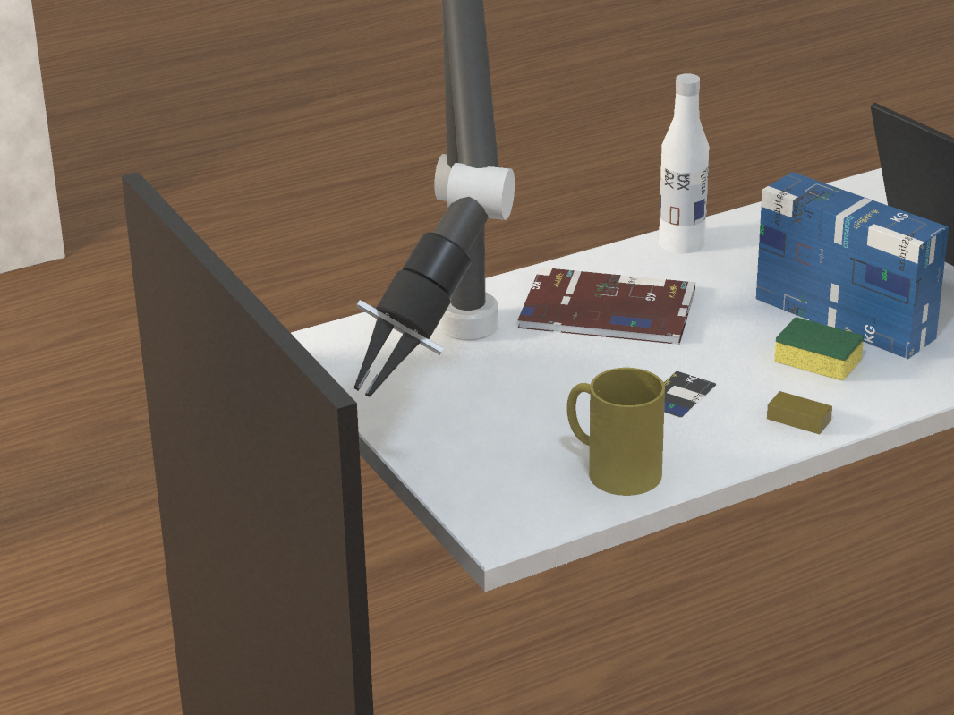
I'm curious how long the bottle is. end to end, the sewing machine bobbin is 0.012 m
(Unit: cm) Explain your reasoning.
Depth ≈ 272.1 cm
Edges: (681, 253), (687, 74)
Apparent size = √((687 − 681)² + (253 − 74)²) = 179 px
Focal length ≈ 2160 px
True size = depth × apparent size ÷ focal length = 272.1 × 179 ÷ 2160 = 22.5 cm
